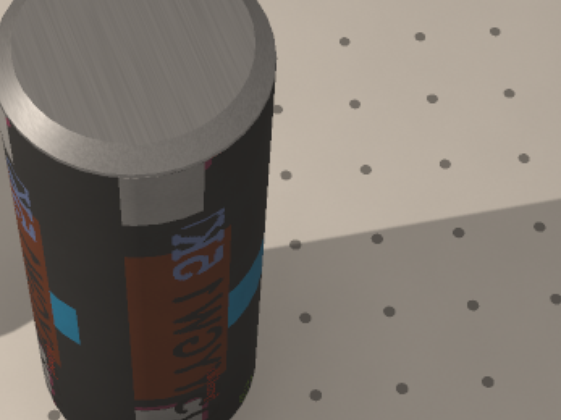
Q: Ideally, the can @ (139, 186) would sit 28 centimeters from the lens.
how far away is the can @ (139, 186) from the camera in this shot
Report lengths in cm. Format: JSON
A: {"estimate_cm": 29.7}
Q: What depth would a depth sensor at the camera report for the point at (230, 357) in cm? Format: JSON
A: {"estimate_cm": 37.6}
